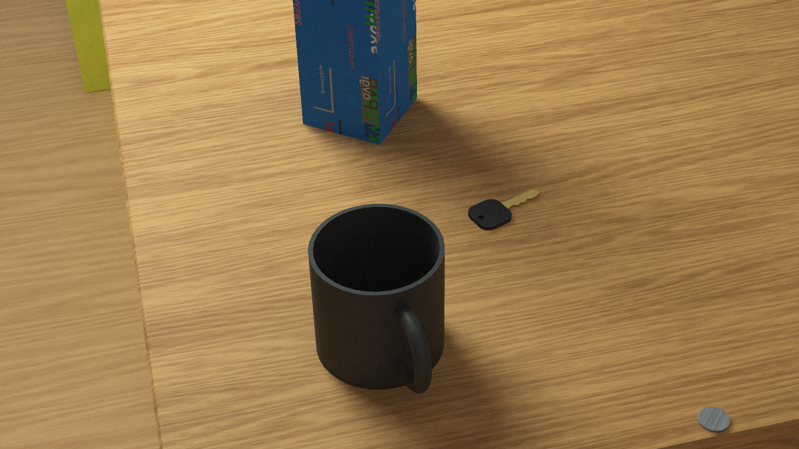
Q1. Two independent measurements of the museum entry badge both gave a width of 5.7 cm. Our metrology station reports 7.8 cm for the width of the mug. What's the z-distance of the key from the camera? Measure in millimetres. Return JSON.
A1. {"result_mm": 916}

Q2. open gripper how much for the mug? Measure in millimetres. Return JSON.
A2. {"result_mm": 78}

